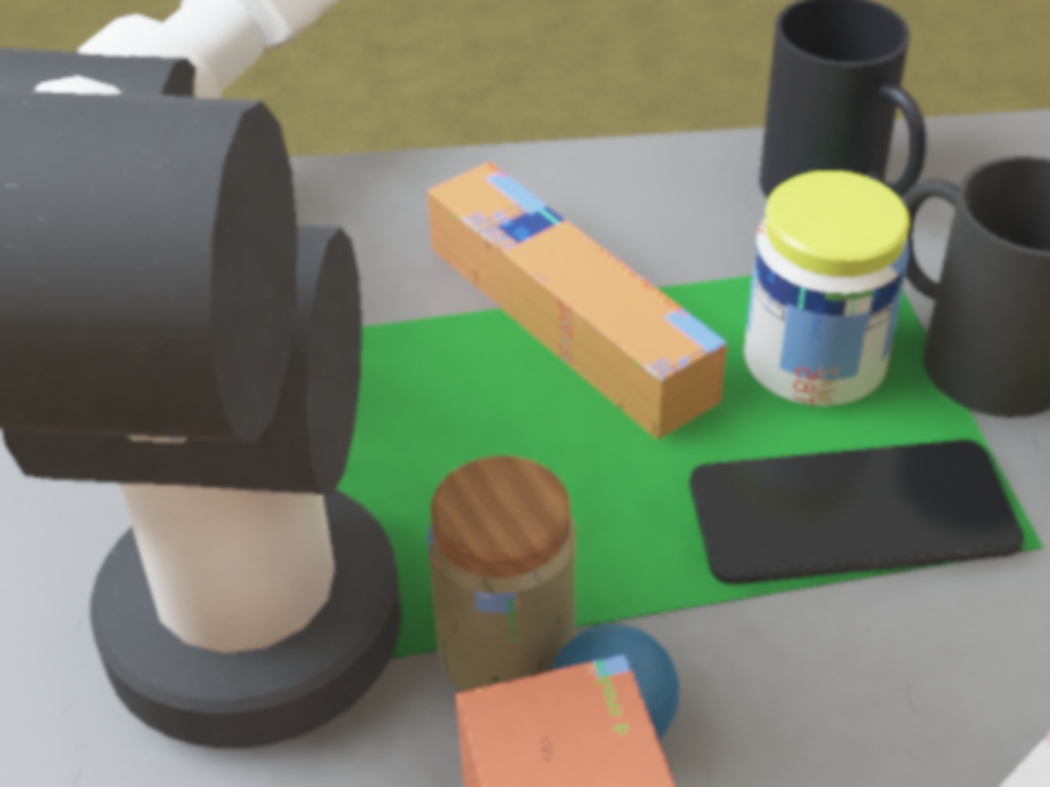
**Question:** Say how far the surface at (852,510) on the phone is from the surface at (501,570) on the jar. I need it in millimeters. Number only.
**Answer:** 217

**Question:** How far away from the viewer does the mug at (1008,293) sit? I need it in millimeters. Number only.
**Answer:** 769

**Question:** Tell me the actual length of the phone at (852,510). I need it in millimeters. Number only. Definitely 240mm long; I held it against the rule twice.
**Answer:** 240

